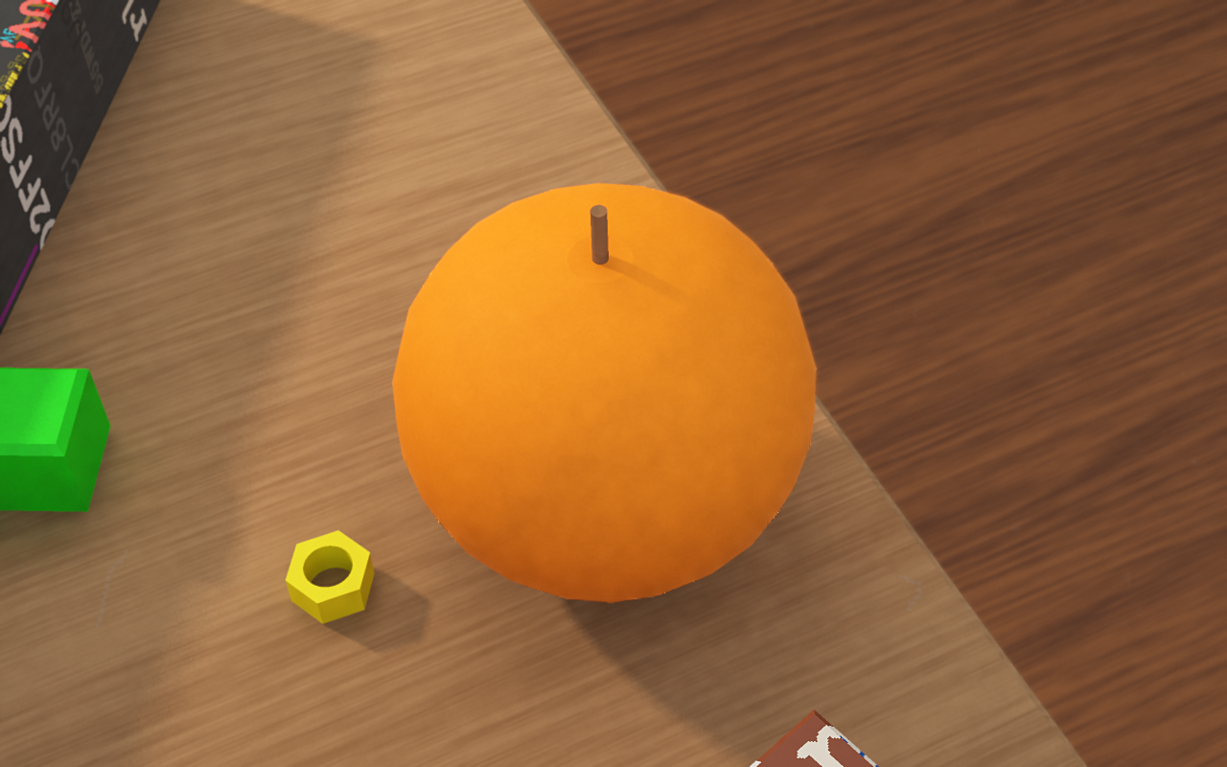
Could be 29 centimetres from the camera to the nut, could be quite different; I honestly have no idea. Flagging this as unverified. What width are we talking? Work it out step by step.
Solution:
Depth ≈ 30.3 cm
Edge pixels: (289, 590), (371, 563)
Apparent size = √((371 - 289)² + (590 - 563)²) = 86 px
Focal length ≈ 1800 px
Physical size = depth × apparent size / focal length = 30.3 × 86 / 1800 = 1.4 cm
